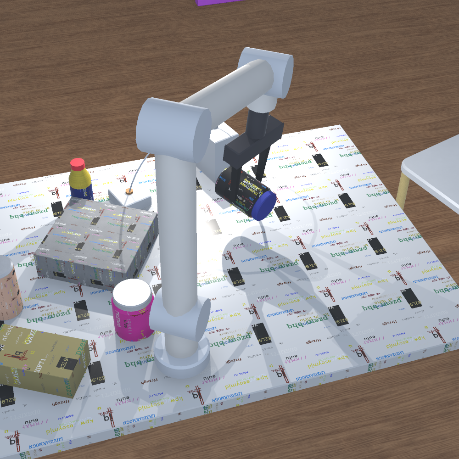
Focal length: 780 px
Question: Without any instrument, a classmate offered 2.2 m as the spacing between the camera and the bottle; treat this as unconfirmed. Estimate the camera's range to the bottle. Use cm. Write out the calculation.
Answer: Actual span ≈ 9.0 cm
Endpoints: (76, 158), (82, 198)
Apparent span = √((82 − 76)² + (198 − 158)²) = 40 px
Distance = focal length × actual span ÷ apparent span = 780 × 9.0 ÷ 40 = 175.5 cm
